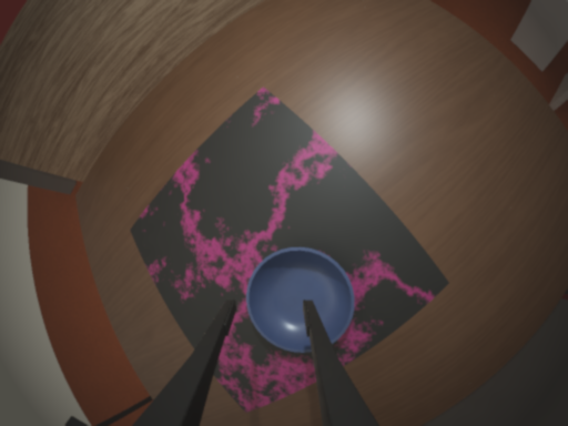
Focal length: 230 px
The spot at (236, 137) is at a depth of 28 cm.
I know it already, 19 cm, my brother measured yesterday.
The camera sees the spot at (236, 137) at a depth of 19 cm.
